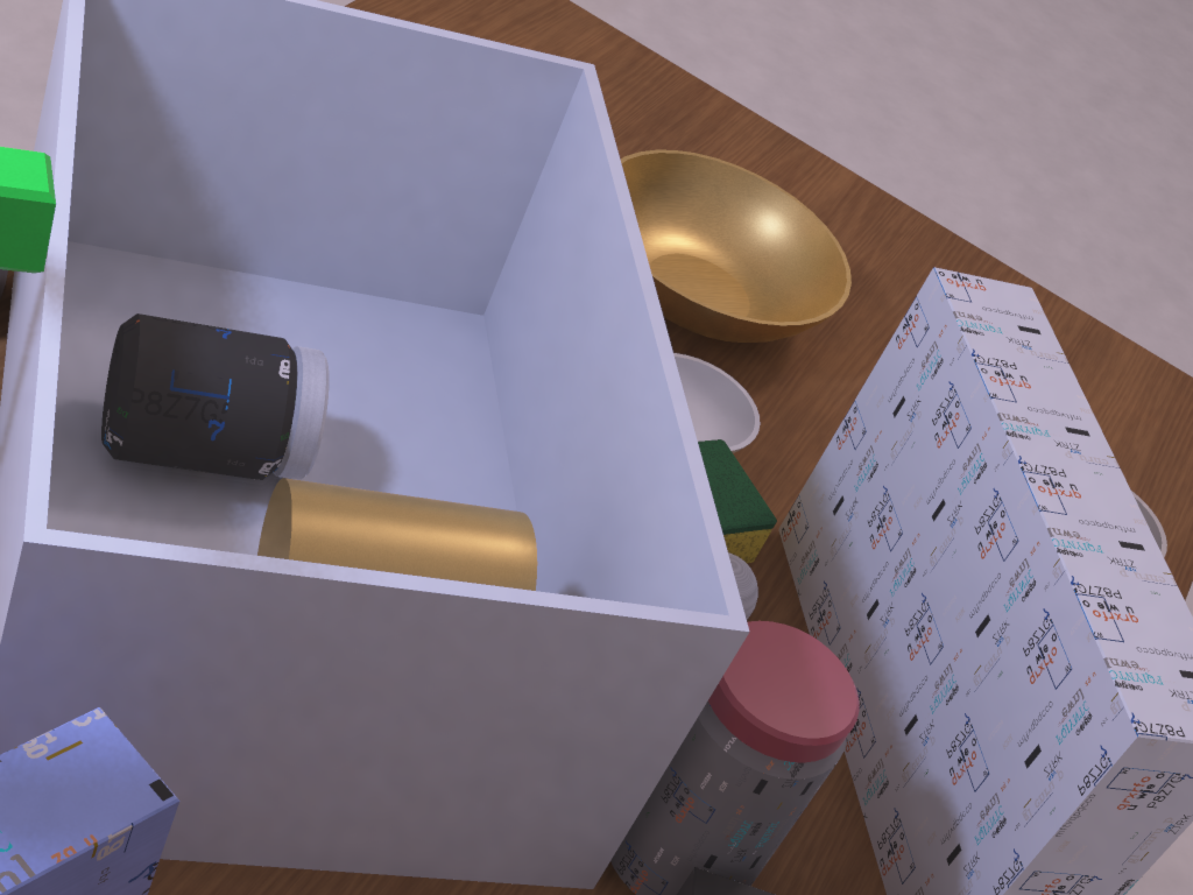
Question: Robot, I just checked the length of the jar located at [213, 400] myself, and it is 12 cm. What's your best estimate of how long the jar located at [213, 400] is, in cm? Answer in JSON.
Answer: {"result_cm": 12}

